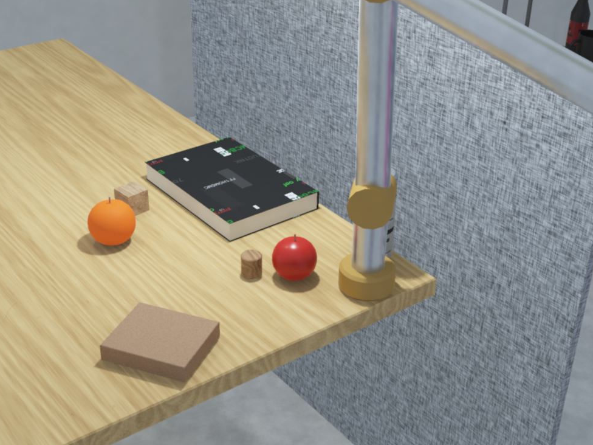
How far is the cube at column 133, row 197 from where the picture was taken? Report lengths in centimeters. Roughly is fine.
Close to 137cm.

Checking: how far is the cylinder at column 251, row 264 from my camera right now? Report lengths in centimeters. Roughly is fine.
Close to 123cm.

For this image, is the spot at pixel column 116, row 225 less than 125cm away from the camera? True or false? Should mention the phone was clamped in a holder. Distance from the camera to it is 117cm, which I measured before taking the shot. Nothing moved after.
True.

